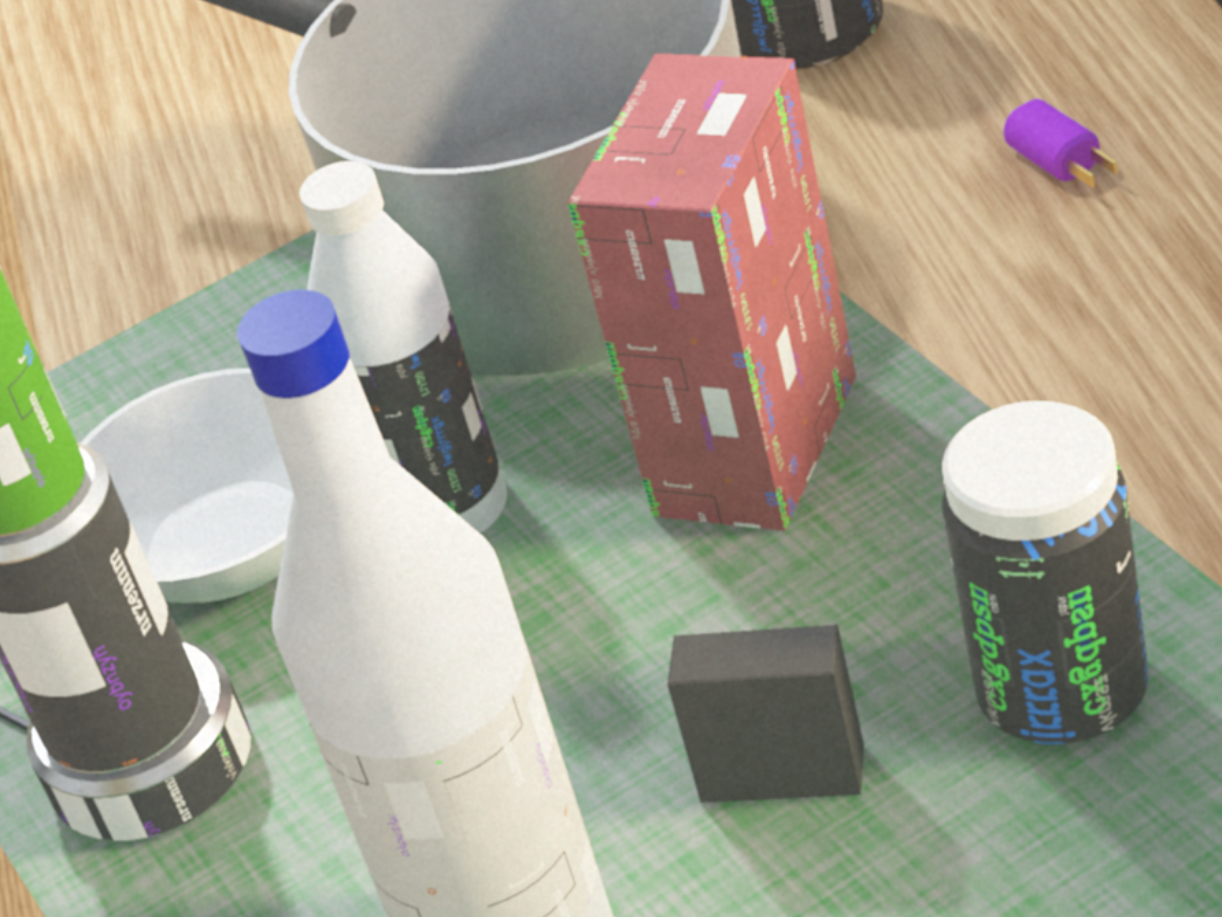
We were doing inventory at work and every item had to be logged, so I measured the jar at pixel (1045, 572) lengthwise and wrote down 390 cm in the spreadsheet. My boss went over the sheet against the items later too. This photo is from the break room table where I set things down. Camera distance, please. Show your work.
390 cm can't be right, so I'll go by the picture.
True span ≈ 12.8 cm
Edge pixels: (1022, 403), (1064, 742)
Span in the image = √((1064 - 1022)² + (742 - 403)²) = 342 px
Focal length ≈ 2940 px
Depth = focal length × true span / span in the image = 2940 × 12.8 / 342 = 110.0 cm
